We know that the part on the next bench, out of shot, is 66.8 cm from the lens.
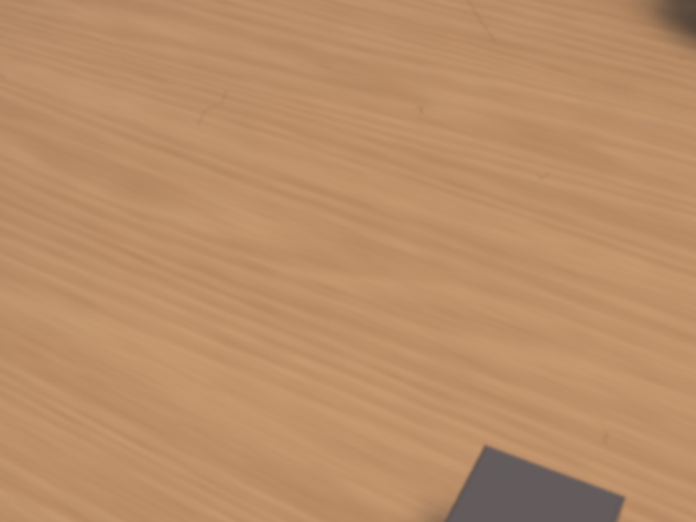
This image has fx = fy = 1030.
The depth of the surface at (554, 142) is 27.2 cm.
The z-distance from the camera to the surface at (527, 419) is 20.4 cm.
